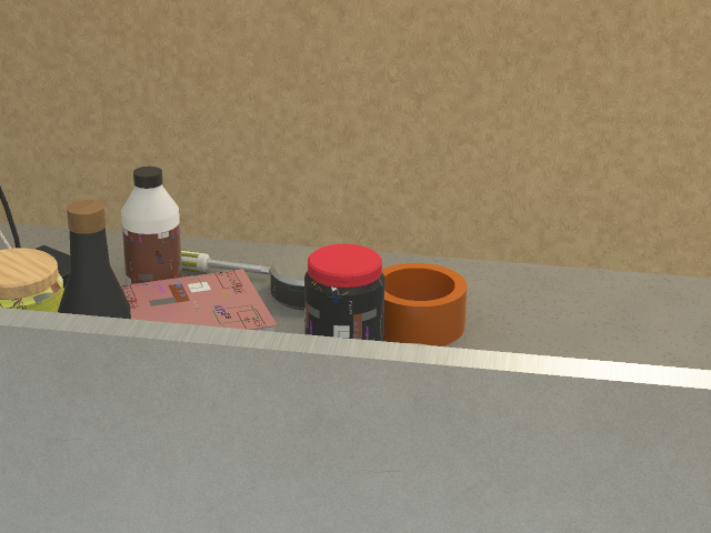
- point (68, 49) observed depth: 70.3 inches
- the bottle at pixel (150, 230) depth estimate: 54 inches
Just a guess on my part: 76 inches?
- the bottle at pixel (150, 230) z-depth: 54 inches
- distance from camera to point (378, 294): 49.7 inches
